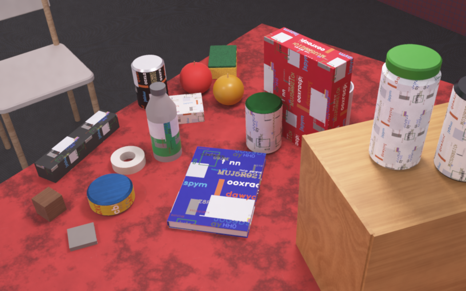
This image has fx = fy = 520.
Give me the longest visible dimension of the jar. 159 mm
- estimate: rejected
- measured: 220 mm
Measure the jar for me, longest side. 220 mm
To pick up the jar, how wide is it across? 91 mm
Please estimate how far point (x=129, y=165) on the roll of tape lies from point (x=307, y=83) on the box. 532 mm
